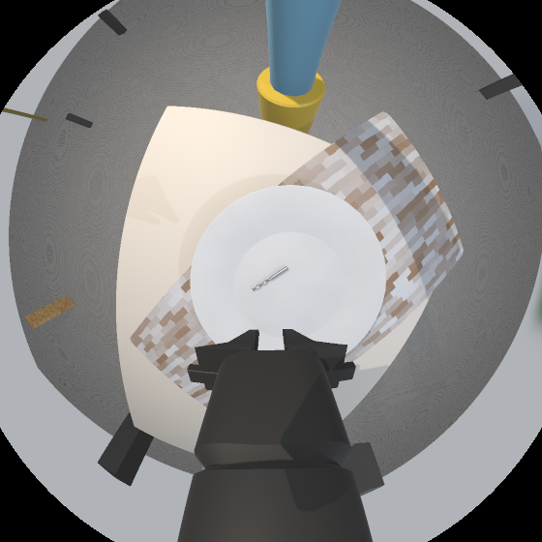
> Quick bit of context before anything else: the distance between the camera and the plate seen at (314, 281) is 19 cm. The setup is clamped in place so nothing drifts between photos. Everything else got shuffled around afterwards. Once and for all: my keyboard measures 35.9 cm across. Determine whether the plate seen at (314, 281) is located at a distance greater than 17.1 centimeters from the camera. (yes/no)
yes
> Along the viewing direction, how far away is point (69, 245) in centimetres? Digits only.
81.8
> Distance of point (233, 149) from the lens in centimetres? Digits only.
16.4
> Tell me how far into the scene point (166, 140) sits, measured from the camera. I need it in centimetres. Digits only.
15.9
